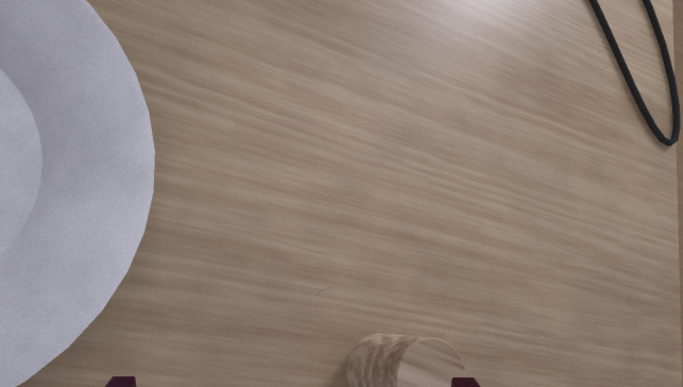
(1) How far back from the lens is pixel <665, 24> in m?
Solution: 0.387
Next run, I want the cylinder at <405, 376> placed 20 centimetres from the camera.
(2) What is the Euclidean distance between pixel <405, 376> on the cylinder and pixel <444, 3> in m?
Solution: 0.205
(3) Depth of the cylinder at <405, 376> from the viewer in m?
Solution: 0.191
